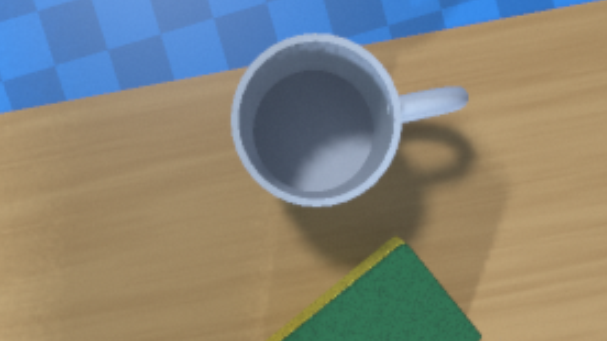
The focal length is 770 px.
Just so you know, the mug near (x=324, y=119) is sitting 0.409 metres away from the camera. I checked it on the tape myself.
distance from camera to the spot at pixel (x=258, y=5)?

0.413 metres

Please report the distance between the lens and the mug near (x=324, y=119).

0.409 metres

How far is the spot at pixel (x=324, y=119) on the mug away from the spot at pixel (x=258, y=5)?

0.069 metres

